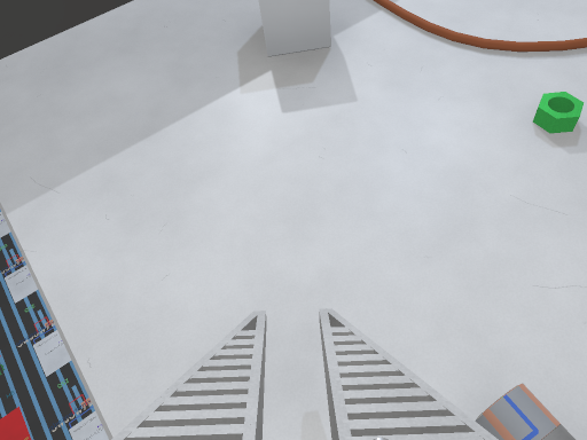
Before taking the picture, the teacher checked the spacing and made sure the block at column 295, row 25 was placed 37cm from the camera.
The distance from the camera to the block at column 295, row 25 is 37cm.
